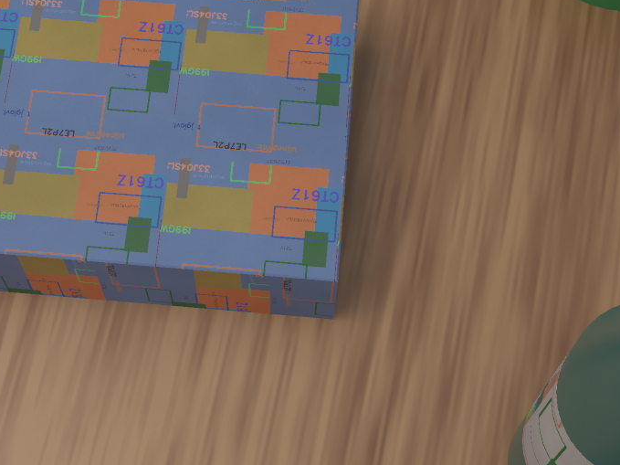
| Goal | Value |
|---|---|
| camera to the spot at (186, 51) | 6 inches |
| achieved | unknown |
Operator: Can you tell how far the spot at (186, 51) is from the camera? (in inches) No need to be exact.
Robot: 24
